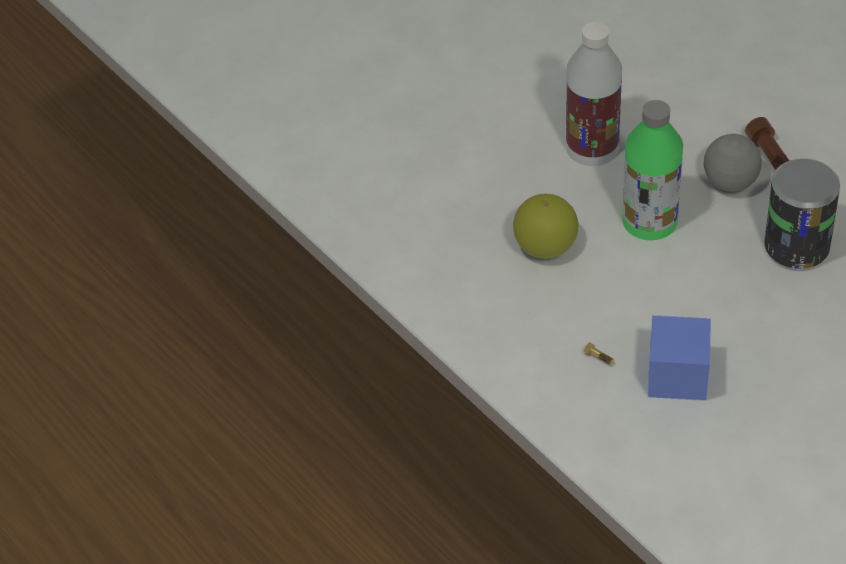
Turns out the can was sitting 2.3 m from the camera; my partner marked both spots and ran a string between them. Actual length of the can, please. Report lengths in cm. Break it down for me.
Depth ≈ 230.0 cm (given)
Edge pixels: (792, 268), (809, 158)
Apparent size = √((809 - 792)² + (268 - 158)²) = 111 px
Focal length ≈ 2000 px
Real size = depth × apparent size / focal length = 230.0 × 111 / 2000 = 12.8 cm
